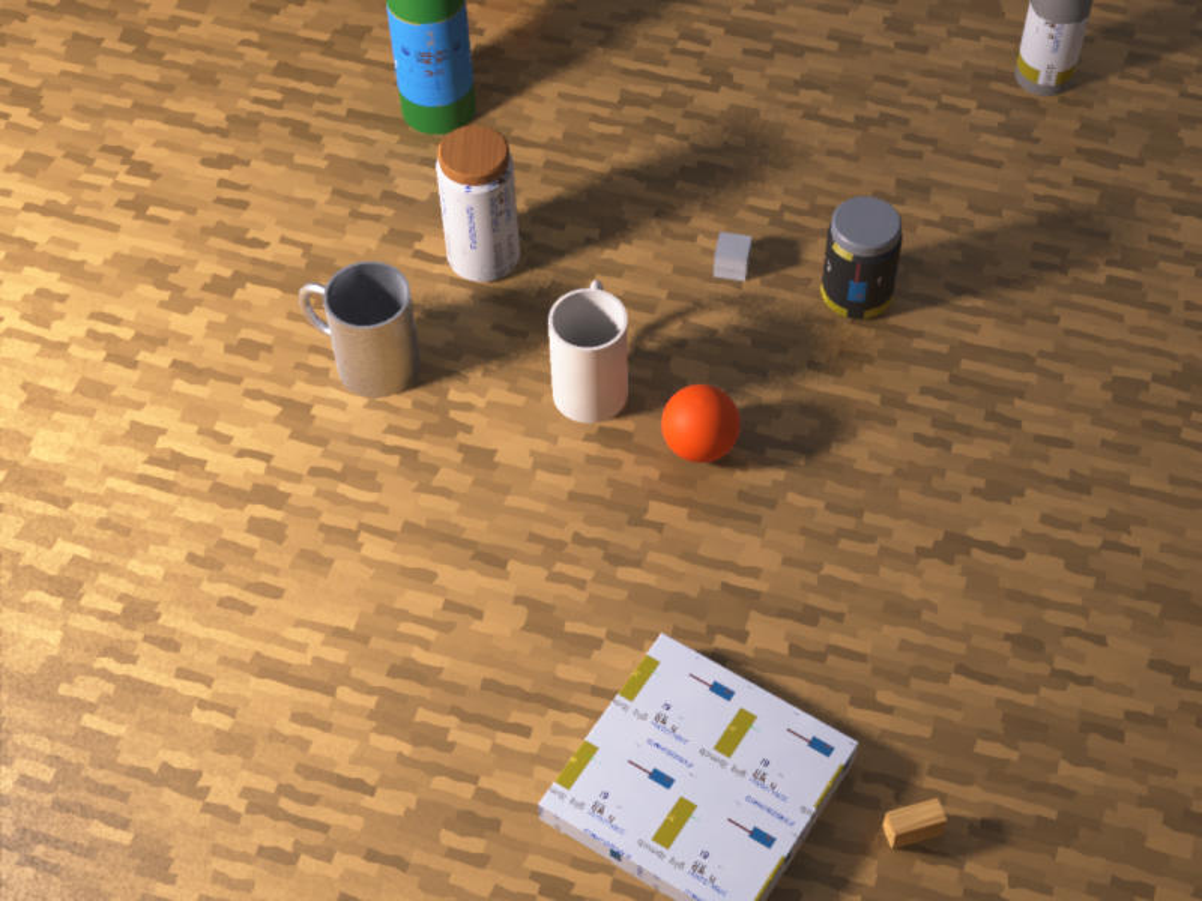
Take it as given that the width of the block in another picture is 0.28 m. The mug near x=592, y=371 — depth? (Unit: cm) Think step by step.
True size ≈ 6.7 cm
Edge pixels: (550, 352), (627, 352)
Size in pixels = 627 - 550 = 77 px
Focal length ≈ 1970 px
Depth = focal length × true size / size in pixels = 1970 × 6.7 / 77 = 171.4 cm
